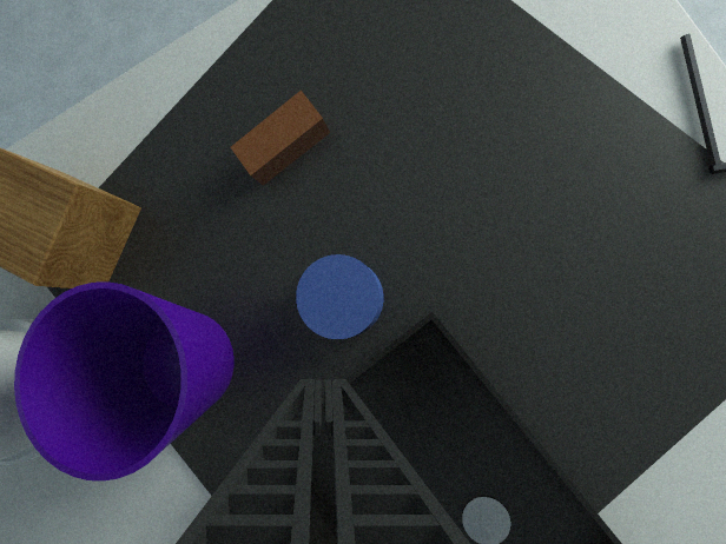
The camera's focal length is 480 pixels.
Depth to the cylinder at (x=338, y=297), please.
~25.8 cm.
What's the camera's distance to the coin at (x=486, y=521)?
~25.8 cm.
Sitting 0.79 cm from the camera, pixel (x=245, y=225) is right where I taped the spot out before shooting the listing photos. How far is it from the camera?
About 29.4 cm, going by the photo. Is 0.79 cm a typo?
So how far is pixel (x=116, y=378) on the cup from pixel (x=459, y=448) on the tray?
~19.6 cm.
